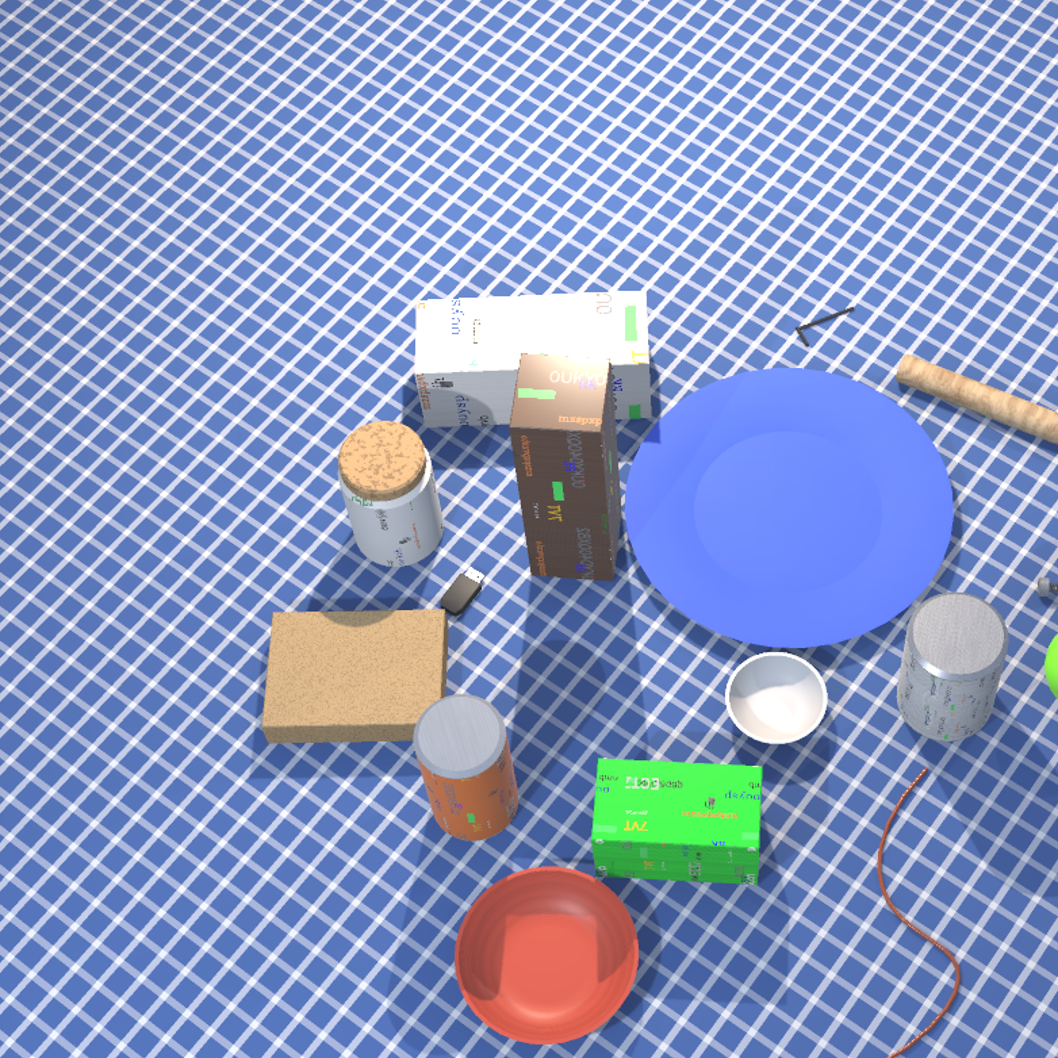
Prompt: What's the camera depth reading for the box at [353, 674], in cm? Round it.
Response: roughly 163 centimetres

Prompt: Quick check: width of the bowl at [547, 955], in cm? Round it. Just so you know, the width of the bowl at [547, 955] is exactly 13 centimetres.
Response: 13 centimetres

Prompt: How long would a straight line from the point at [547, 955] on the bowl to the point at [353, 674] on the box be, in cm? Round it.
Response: roughly 26 centimetres

